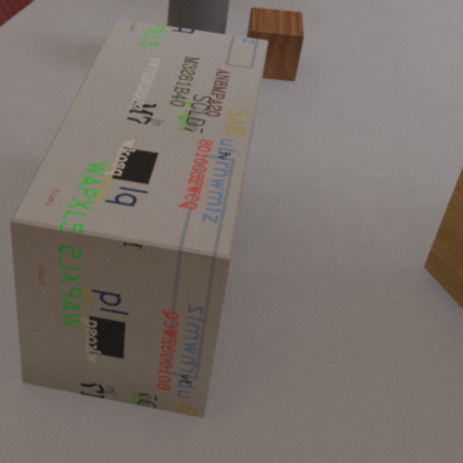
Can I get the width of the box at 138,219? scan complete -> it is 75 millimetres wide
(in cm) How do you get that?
Real size ≈ 7.5 cm (as stated)
So the width is 7.5 cm.
